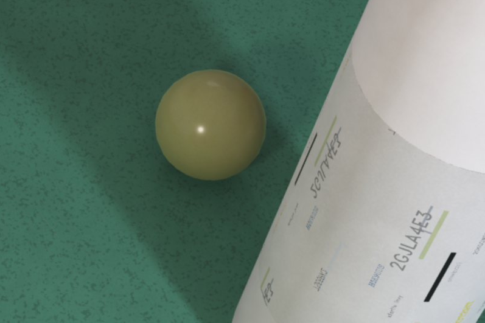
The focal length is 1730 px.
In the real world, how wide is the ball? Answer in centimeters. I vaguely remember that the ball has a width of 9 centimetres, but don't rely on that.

4.2

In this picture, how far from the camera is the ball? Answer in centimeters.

64.7

